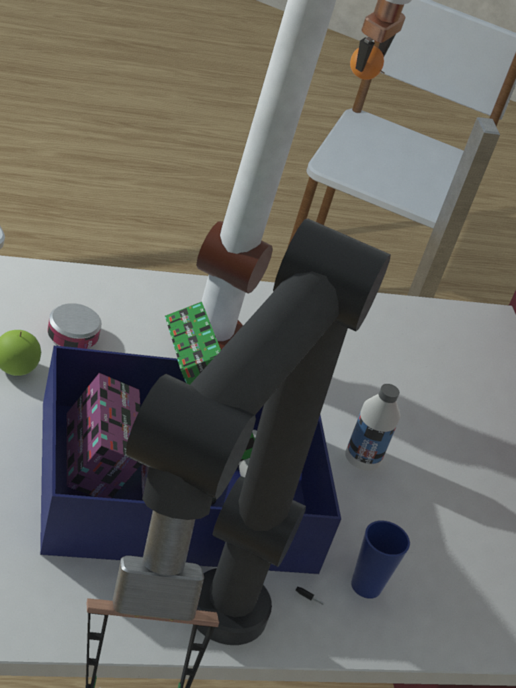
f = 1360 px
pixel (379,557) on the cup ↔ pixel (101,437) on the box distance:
0.4 meters
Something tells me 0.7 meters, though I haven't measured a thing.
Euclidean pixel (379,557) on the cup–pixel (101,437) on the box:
0.4 meters
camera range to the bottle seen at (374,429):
2.1 meters
